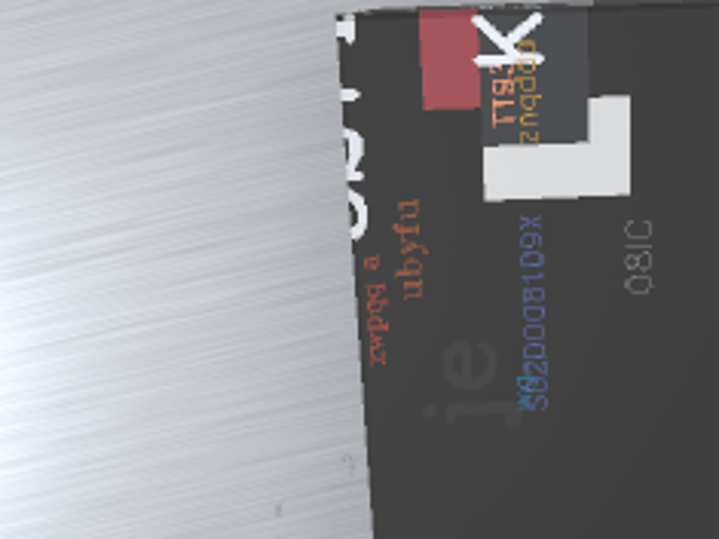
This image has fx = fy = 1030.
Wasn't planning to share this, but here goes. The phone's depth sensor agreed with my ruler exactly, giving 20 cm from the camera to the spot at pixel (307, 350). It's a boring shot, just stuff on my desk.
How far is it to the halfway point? 10 cm
